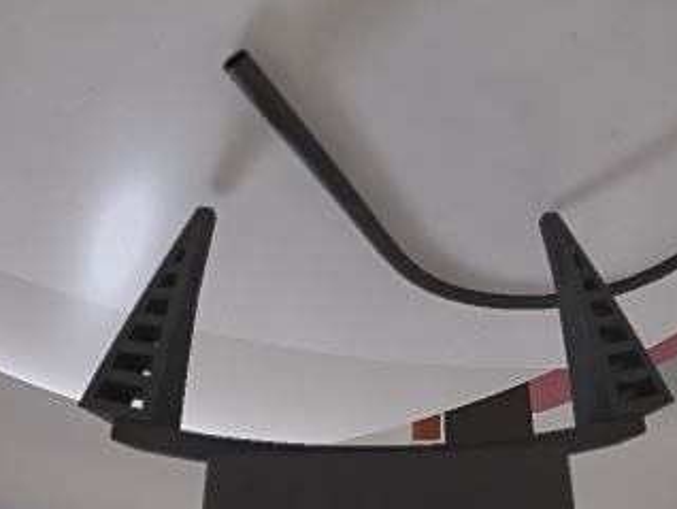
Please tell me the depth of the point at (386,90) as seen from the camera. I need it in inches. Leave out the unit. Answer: 4
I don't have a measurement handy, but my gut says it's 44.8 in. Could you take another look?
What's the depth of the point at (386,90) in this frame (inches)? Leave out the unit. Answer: 4
